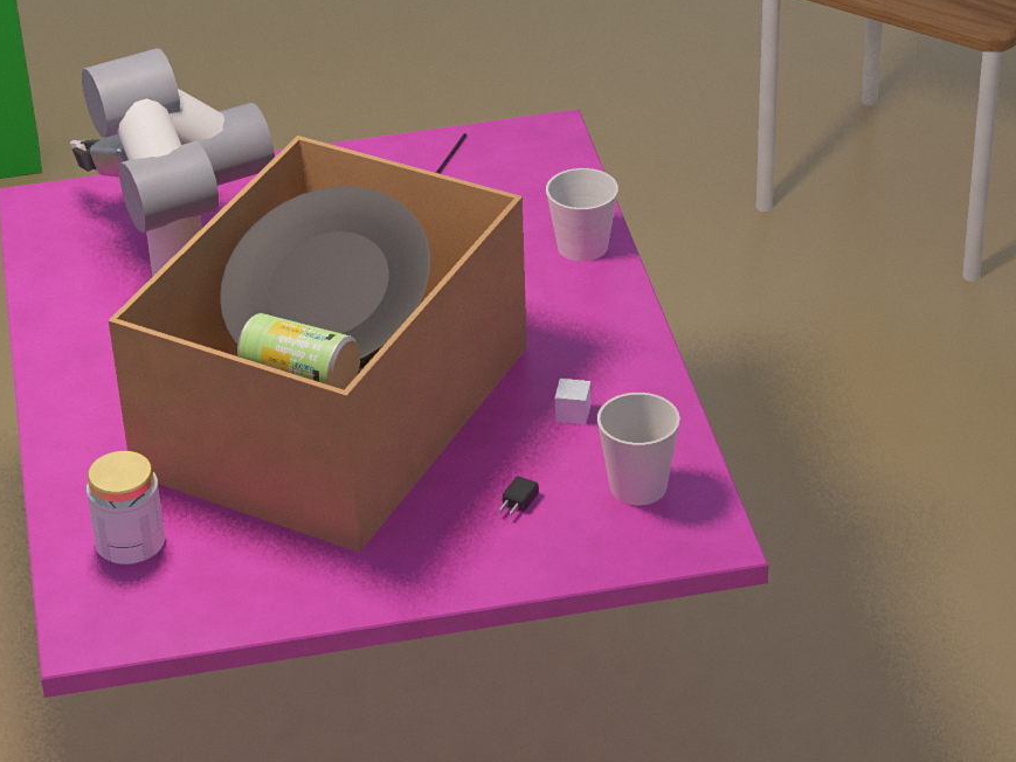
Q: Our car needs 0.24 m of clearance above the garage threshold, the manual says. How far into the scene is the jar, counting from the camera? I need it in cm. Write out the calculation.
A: True size ≈ 7.4 cm
Edges: (90, 512), (159, 502)
Size in pixels = √((159 - 90)² + (512 - 502)²) = 70 px
Focal length ≈ 2720 px
Depth = focal length · true size / size in pixels = 2720 · 7.4 / 70 = 287.5 cm
